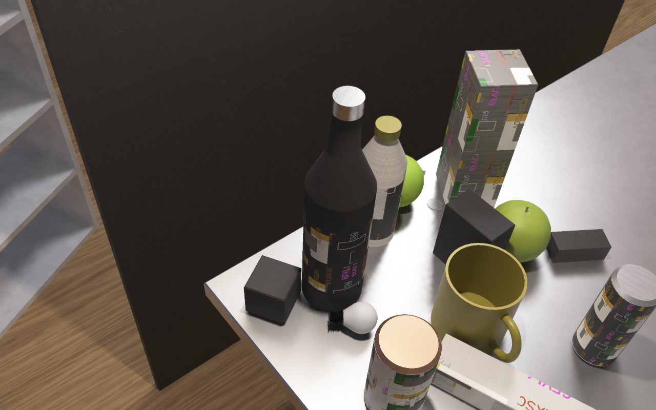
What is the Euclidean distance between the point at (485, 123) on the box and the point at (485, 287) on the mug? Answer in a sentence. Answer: Taking depth into account, the point at (485, 123) on the box and the point at (485, 287) on the mug are 20.1 centimeters apart.
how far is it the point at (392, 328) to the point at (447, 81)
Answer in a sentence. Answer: Measured in 3D, the distance from the point at (392, 328) to the point at (447, 81) is 104.5 centimeters.
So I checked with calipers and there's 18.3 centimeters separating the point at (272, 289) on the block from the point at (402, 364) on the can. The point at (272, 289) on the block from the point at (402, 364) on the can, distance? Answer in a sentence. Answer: The distance from the point at (272, 289) on the block to the point at (402, 364) on the can is 18.3 centimeters.
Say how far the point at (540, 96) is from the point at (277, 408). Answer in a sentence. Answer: The segment joining the point at (540, 96) and the point at (277, 408) has a length of 89.5 centimeters.
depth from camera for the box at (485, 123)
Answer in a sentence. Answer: The camera sees the box at (485, 123) at a depth of 73.7 centimeters.
